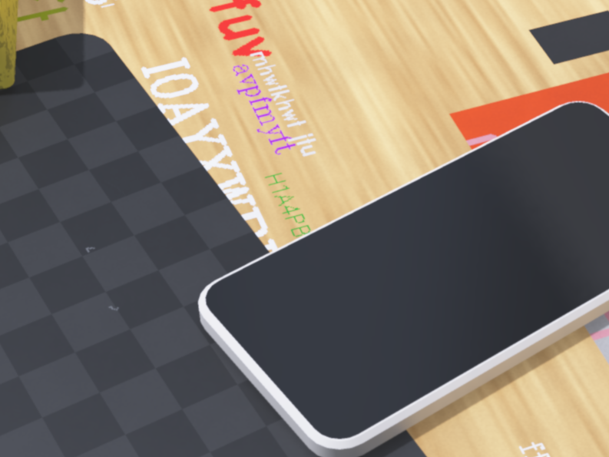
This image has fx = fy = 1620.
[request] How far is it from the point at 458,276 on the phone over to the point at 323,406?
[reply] 6cm
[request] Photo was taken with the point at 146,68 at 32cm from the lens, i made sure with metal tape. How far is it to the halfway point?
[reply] 16cm
